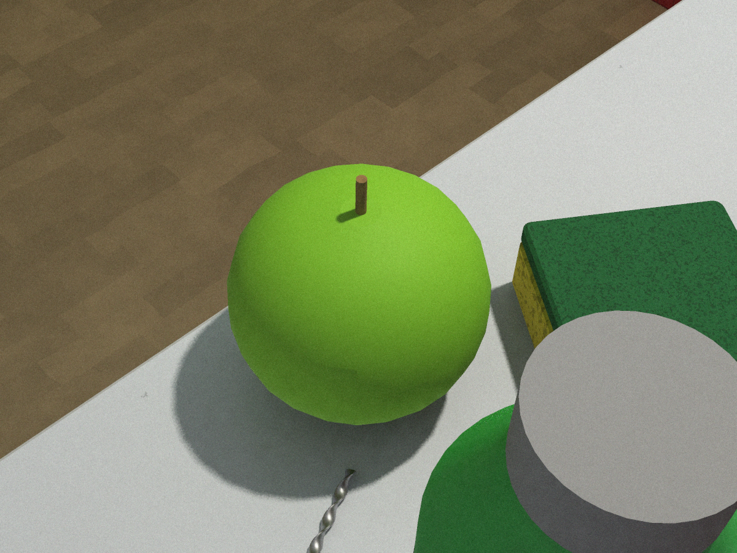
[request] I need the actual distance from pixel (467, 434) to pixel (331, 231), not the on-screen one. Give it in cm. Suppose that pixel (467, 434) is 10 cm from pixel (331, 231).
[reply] 10 centimeters
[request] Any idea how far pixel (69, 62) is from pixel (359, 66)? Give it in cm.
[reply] Straight line: 64.8 centimeters.
